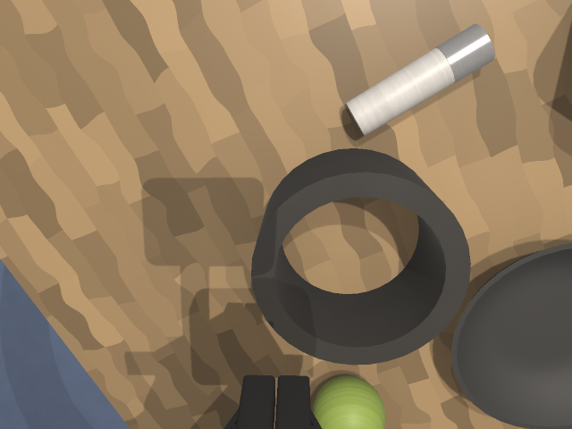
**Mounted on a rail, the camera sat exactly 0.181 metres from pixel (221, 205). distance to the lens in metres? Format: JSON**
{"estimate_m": 0.181}

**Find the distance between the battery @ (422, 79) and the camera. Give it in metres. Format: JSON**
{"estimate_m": 0.145}

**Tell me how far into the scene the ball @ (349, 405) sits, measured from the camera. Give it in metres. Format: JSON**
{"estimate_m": 0.183}

